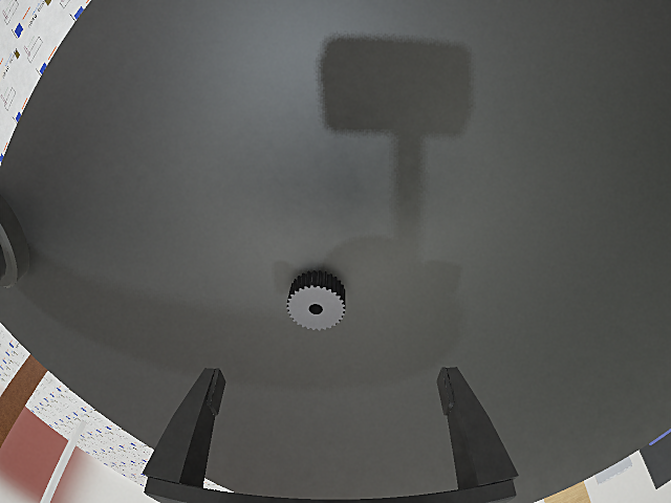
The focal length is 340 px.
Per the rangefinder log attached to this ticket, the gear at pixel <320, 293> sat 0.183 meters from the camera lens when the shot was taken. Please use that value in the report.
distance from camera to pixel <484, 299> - 0.201 meters
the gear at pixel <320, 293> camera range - 0.183 meters
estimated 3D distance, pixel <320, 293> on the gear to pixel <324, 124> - 0.089 meters
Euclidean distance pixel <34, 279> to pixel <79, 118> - 0.166 meters
